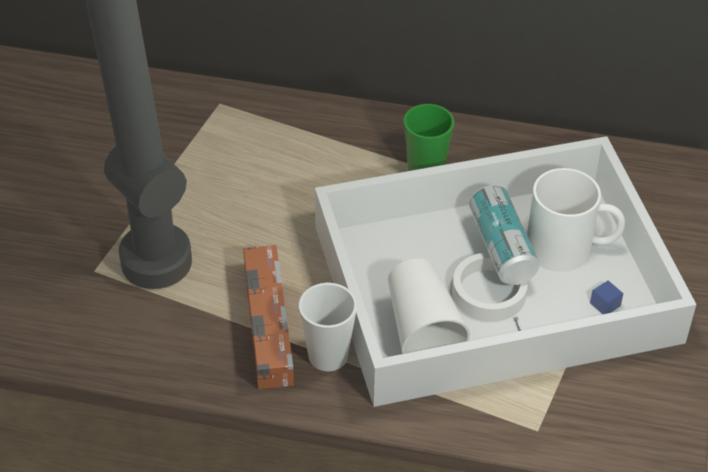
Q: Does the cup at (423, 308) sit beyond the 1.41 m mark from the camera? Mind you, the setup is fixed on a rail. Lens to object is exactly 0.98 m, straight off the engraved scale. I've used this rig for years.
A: no
